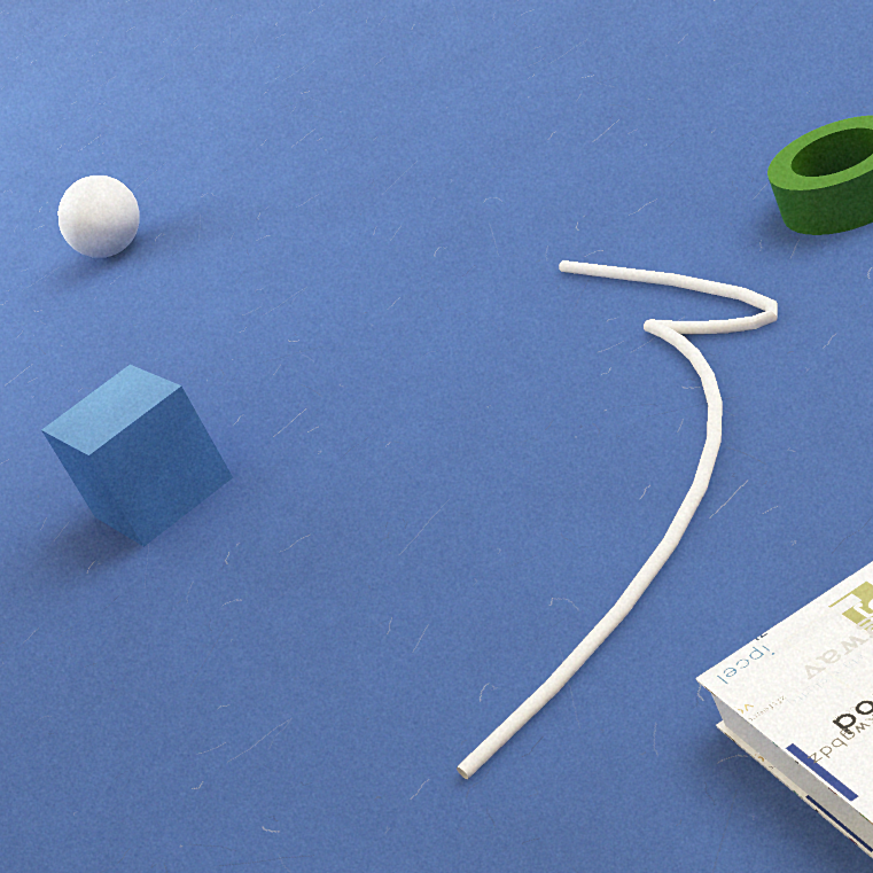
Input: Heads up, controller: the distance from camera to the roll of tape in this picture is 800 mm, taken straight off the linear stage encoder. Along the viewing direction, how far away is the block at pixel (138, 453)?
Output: That's 859 mm.
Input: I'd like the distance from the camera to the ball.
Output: 1176 mm from the camera.
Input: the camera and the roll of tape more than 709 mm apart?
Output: Yes.
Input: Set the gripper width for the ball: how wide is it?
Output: 53 mm
